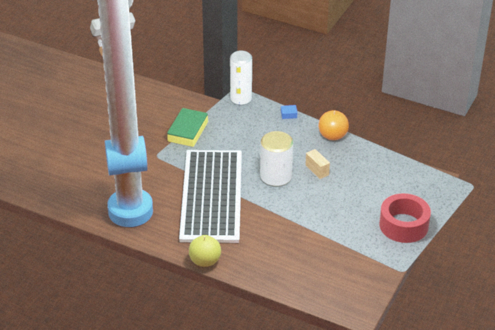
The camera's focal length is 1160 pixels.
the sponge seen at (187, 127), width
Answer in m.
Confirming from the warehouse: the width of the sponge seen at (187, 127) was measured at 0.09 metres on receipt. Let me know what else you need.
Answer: 0.09 metres
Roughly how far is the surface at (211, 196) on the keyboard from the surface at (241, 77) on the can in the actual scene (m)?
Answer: roughly 0.44 metres
